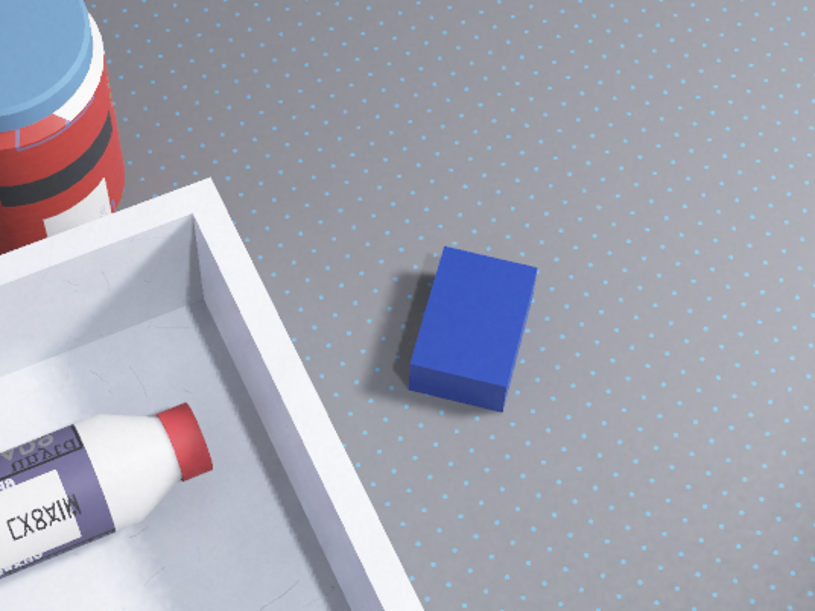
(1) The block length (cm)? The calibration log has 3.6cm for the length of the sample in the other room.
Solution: 6.5cm.
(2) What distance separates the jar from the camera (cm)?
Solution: 78.9cm.
